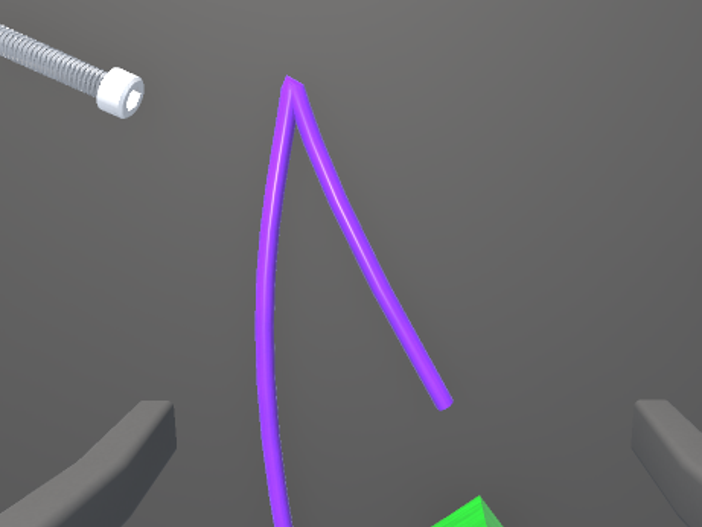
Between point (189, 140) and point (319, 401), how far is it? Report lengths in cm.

10.8 centimeters

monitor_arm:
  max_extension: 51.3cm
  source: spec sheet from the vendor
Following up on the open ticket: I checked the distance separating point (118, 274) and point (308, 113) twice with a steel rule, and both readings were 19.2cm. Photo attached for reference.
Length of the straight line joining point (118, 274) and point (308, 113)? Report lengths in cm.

19.2 centimeters

